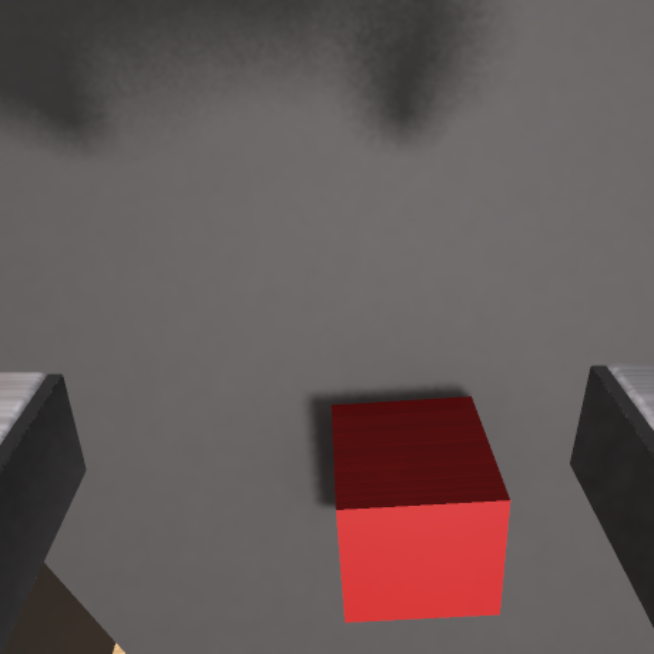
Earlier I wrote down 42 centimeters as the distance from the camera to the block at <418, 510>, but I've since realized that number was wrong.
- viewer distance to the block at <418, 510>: 19 centimeters
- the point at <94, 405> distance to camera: 23 centimeters
